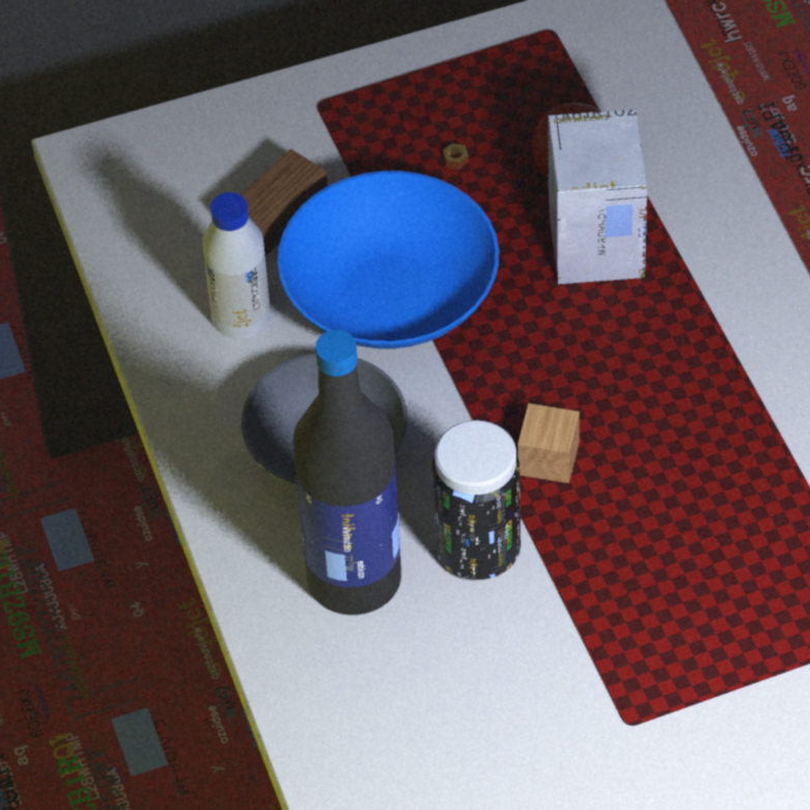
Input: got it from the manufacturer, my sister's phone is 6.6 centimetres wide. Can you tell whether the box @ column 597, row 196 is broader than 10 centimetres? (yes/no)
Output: No
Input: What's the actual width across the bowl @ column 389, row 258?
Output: I'd estimate 18 centimetres.
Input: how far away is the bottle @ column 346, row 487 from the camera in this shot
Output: It's 286 centimetres away.
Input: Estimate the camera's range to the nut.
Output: Around 327 centimetres.
